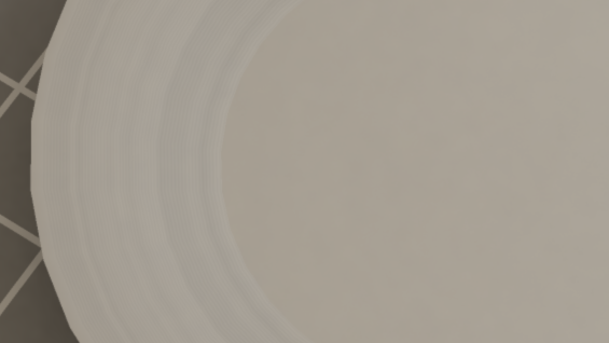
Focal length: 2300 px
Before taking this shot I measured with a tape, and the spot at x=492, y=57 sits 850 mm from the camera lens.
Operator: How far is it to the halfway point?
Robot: 425 mm.
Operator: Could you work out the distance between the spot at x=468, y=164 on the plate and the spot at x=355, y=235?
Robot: 49 mm.
